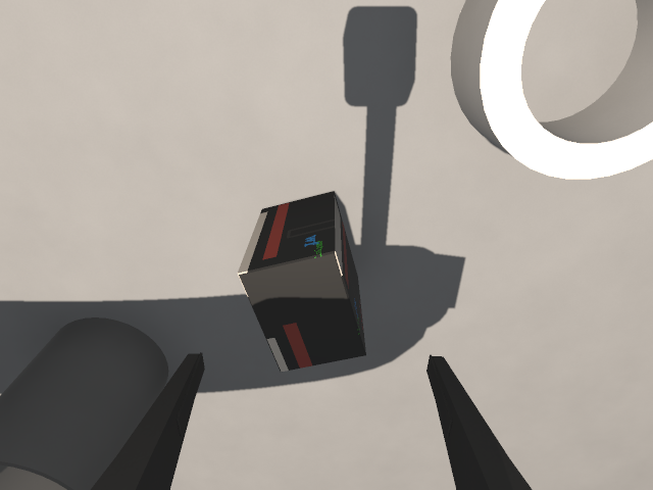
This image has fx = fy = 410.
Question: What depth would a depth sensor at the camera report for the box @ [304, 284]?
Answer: 7.4 inches.

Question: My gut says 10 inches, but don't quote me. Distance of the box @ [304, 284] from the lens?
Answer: 7.4 inches.

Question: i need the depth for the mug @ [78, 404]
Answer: 9.3 inches.

